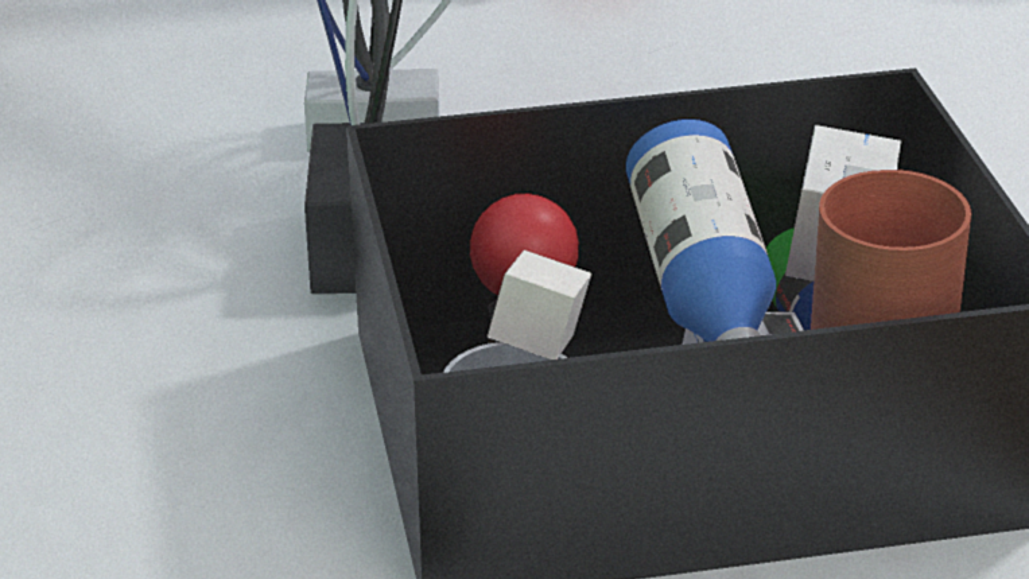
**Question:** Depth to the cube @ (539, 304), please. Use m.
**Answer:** Close to 1.39m.

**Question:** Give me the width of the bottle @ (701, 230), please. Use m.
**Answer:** It measures about 0.07m.

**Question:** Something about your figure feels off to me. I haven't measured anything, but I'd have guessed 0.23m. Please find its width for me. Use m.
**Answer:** roughly 0.07m

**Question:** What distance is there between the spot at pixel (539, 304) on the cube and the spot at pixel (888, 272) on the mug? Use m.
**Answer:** It comes to 0.21m.

